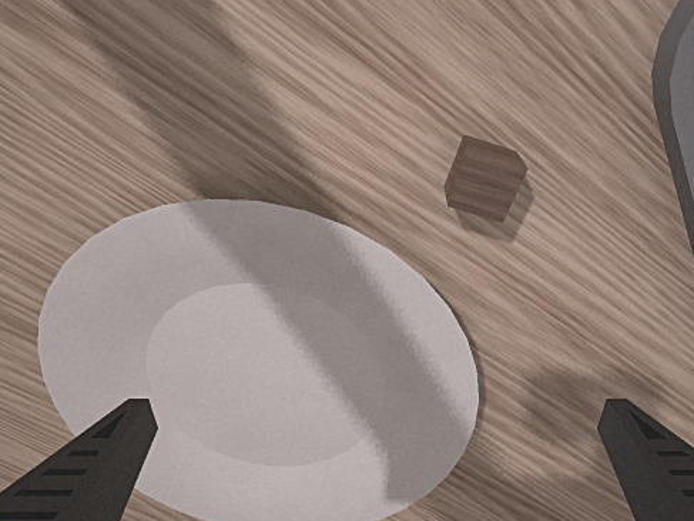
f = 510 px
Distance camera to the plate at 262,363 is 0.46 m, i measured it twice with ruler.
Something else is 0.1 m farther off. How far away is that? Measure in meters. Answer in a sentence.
That comes to 0.56 m.
